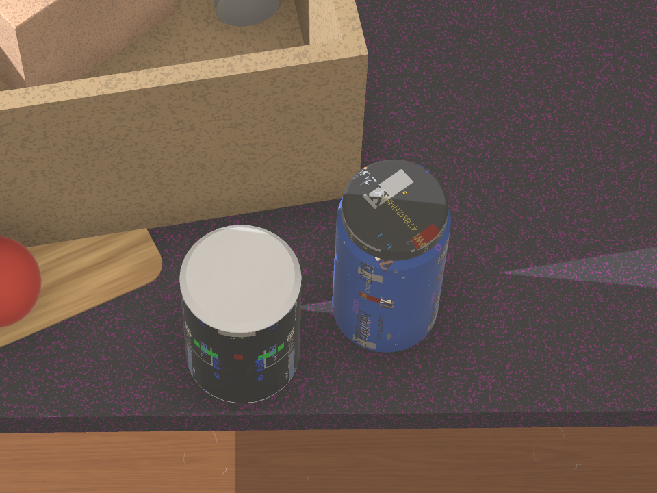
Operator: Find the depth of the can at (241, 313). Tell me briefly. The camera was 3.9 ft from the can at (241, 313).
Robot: 3.9 ft.
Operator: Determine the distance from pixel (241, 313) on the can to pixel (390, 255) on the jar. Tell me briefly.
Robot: 0.3 ft
